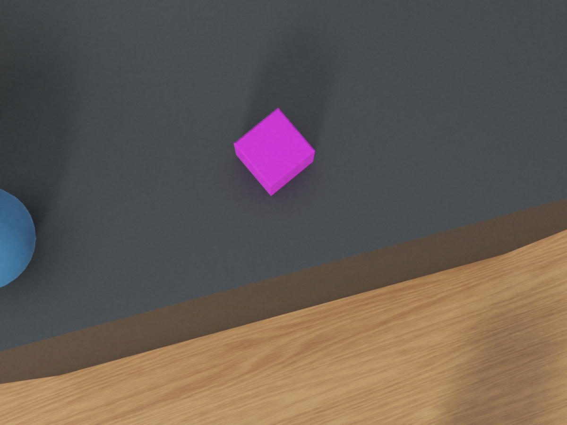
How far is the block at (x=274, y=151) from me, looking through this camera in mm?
about 342 millimetres
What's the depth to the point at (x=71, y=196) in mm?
about 361 millimetres
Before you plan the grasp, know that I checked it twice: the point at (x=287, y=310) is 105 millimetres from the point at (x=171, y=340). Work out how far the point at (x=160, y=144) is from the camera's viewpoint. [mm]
about 366 millimetres
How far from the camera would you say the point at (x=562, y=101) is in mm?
about 370 millimetres
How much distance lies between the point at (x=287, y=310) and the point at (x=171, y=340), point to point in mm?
105 millimetres
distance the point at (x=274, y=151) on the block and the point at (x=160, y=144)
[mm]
about 52 millimetres
